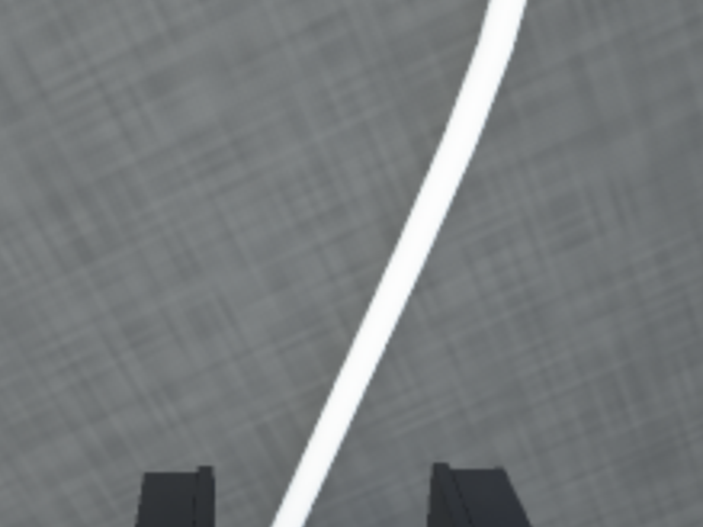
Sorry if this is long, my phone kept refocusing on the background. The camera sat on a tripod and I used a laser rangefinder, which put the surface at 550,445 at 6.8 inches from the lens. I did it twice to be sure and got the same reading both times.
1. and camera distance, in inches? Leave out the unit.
6.8
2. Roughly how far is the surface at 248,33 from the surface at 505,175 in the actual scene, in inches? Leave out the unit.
1.9
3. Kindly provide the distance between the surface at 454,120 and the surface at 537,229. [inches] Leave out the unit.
1.1
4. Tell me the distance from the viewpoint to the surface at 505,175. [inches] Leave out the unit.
5.9
